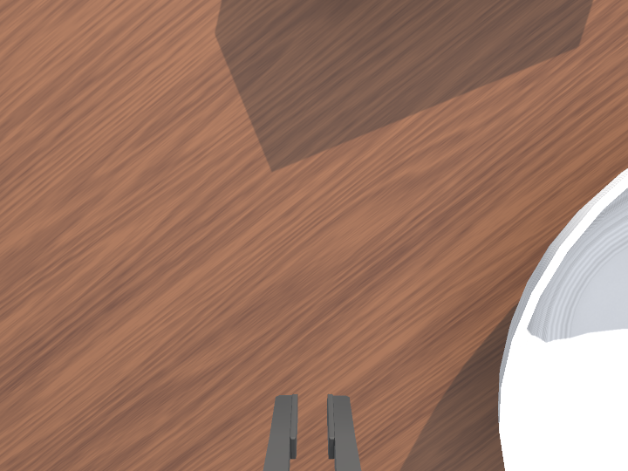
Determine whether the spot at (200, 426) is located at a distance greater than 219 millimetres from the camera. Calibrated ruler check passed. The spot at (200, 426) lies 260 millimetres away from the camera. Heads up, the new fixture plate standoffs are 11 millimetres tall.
yes
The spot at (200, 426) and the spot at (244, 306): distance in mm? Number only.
69
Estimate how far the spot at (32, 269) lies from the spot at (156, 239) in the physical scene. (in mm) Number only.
57
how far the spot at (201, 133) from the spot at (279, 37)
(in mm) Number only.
54
